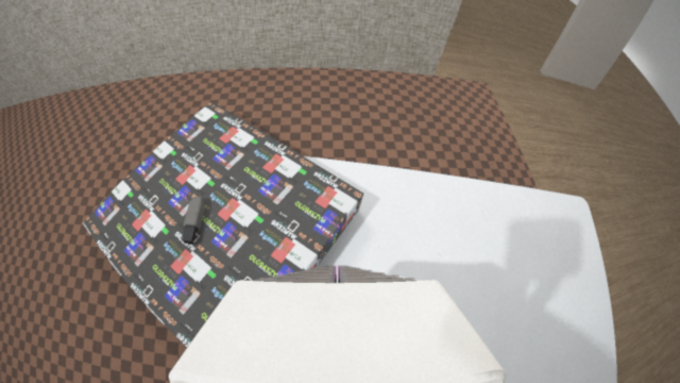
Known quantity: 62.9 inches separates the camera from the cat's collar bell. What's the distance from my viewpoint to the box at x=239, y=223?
About 8.5 inches
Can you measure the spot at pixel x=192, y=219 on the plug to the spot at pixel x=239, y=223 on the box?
About 1.4 inches
